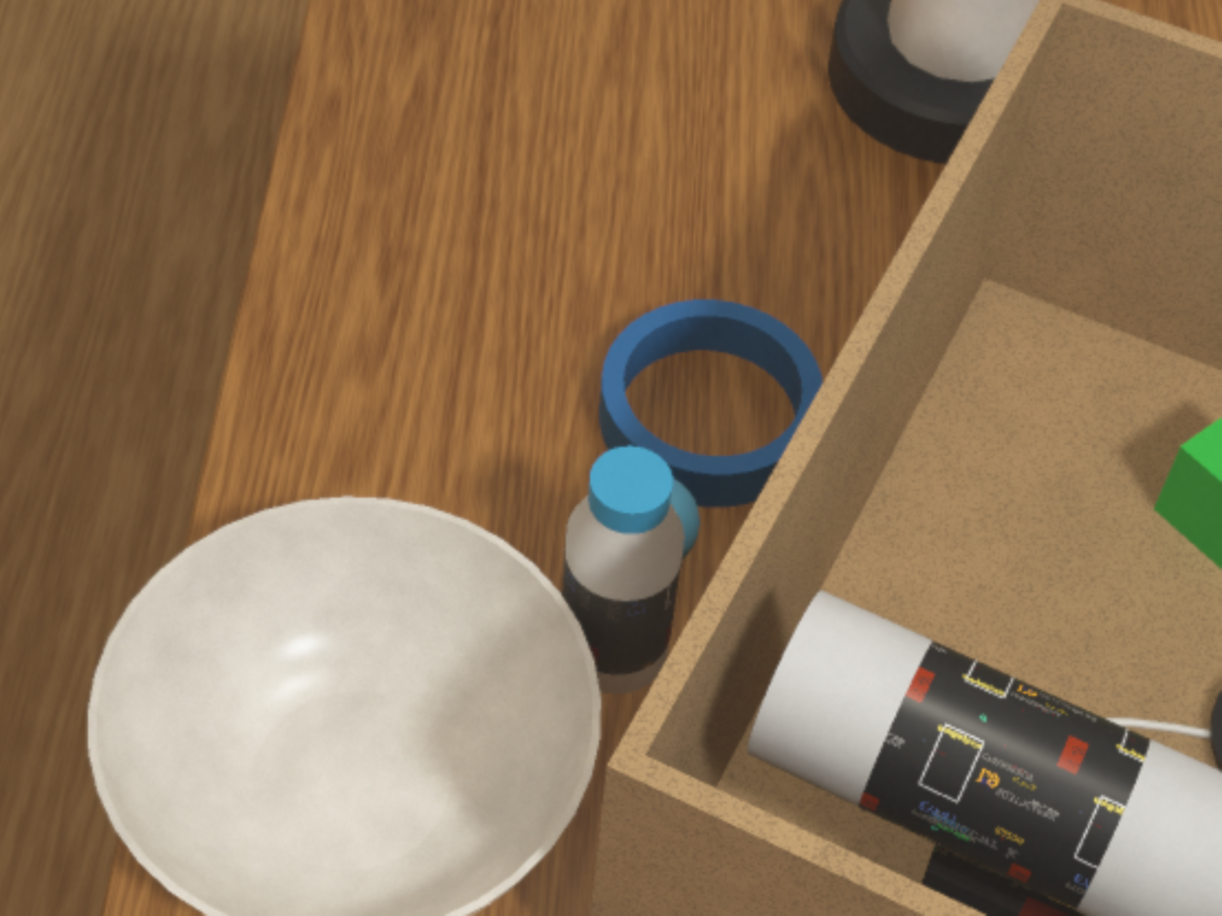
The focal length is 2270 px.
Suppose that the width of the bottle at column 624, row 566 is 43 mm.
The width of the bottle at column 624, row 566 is 43 mm.
